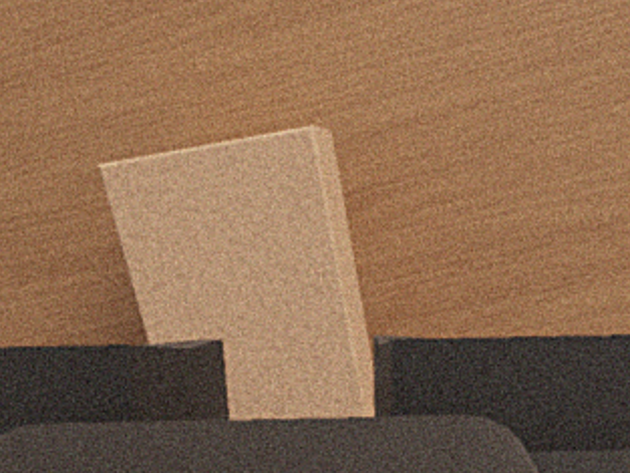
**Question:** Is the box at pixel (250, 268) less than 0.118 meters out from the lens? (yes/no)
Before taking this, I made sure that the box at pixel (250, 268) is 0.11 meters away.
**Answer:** yes

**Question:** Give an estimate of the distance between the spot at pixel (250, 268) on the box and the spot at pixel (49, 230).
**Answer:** about 0.095 meters

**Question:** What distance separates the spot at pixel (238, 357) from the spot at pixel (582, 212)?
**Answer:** about 0.112 meters

